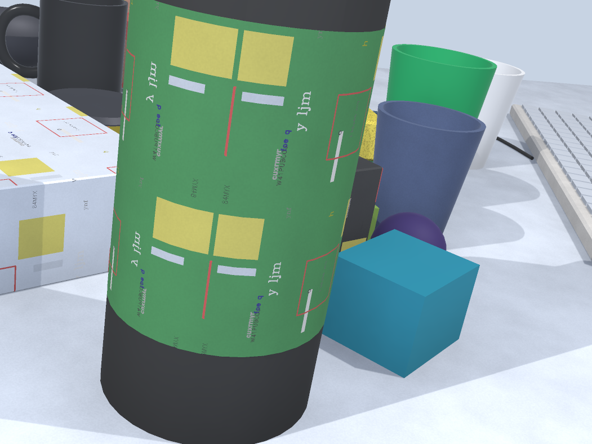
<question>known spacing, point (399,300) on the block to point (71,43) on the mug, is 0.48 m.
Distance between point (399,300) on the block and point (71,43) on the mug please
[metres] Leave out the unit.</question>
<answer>0.48</answer>
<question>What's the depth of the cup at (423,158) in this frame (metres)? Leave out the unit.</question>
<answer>0.538</answer>
